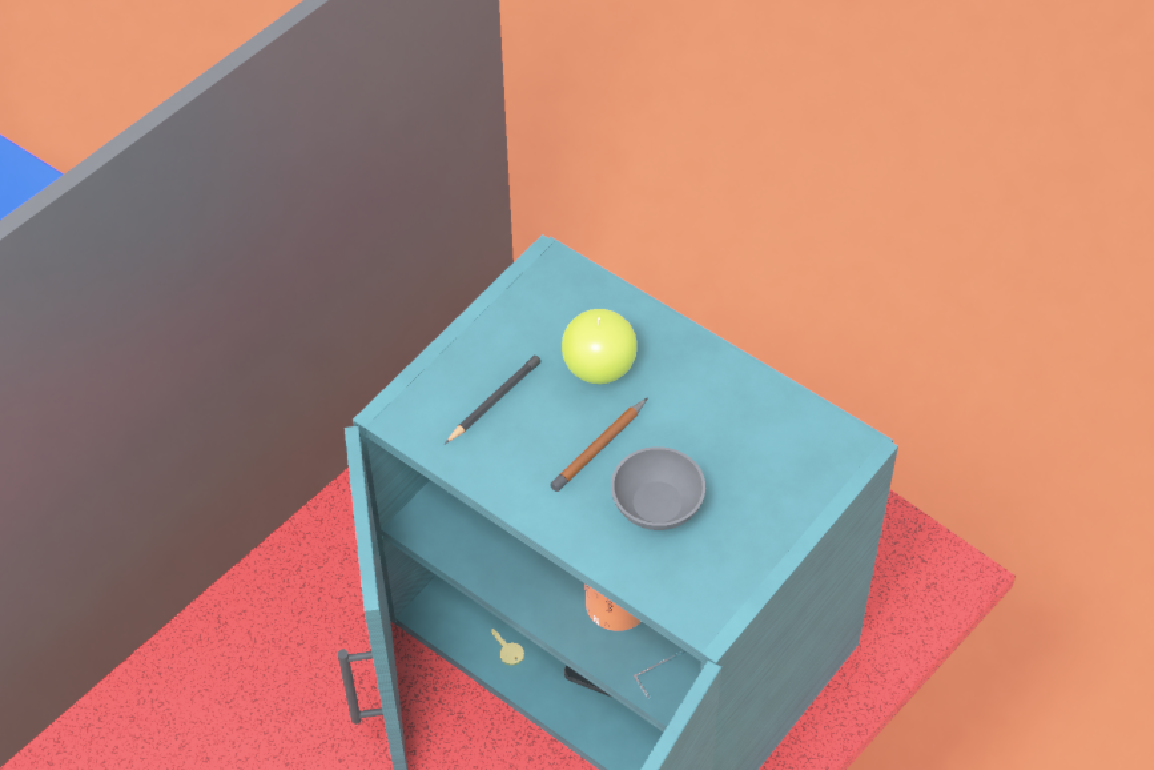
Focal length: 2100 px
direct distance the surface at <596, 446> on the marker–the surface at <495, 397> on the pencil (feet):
0.4
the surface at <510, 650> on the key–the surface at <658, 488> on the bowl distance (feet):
1.3
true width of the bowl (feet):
0.3
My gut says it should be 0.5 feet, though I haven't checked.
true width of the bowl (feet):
0.3
